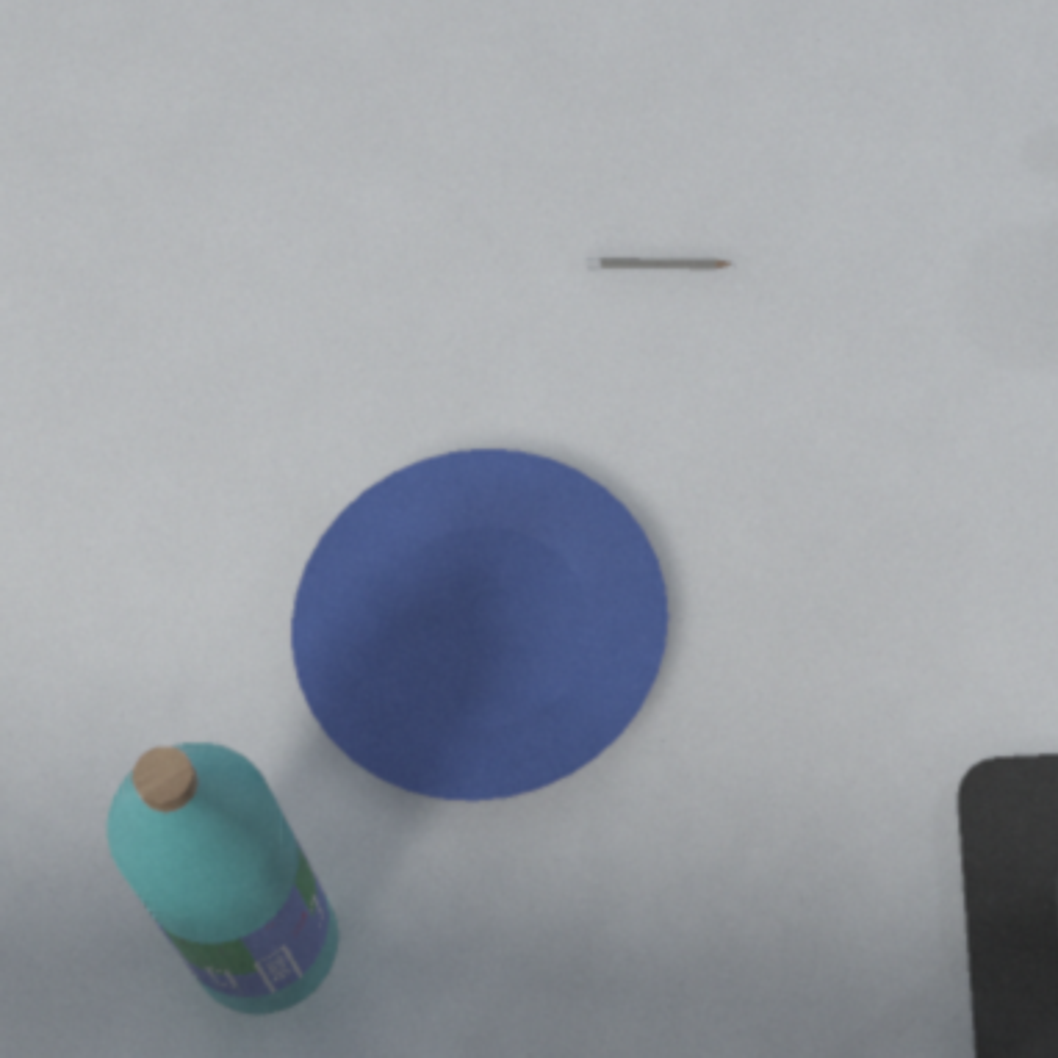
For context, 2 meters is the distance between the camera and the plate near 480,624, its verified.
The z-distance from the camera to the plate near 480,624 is 2 meters.
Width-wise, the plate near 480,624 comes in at 0.22 meters.
